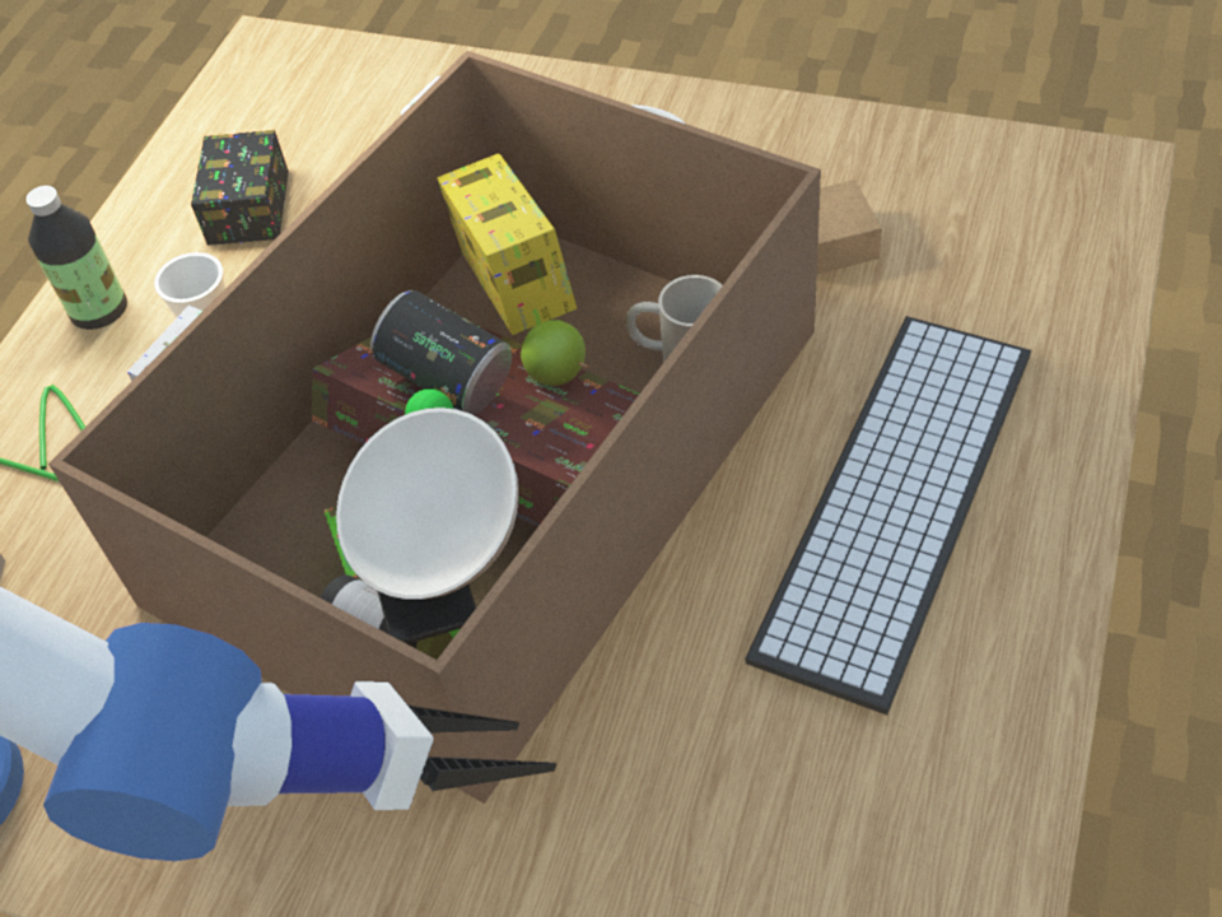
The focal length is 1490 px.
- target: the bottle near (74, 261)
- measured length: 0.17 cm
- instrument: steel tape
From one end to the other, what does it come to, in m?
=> I think there's been a mix-up: it looks like 0.17 meters, not 0.17 cm.
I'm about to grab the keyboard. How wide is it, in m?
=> Roughly 0.13 meters.
